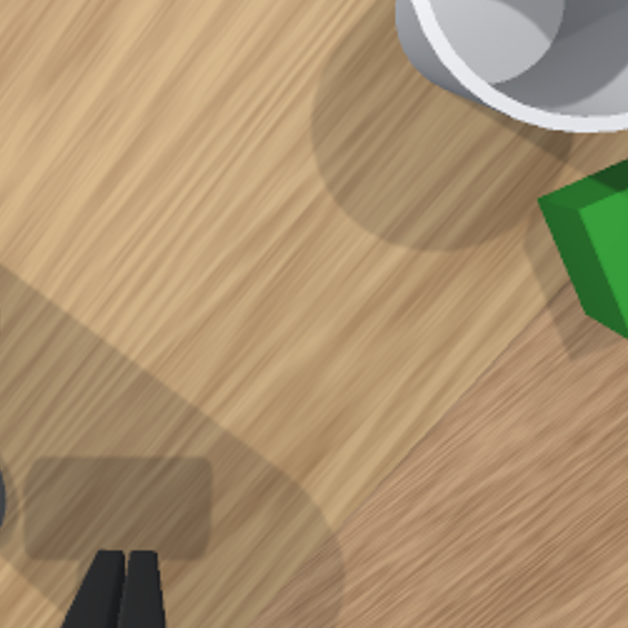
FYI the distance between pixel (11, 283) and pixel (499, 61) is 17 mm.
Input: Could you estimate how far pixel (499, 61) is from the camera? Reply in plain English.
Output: Looks like 26.9 cm.
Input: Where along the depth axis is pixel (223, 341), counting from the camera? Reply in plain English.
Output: 28.8 cm, roughly.
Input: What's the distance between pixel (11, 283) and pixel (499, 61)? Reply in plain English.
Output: That 17 mm doesn't fit this picture. I'd estimate 17 cm.
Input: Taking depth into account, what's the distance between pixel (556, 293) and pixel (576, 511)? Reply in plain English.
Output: About 7.4 cm.
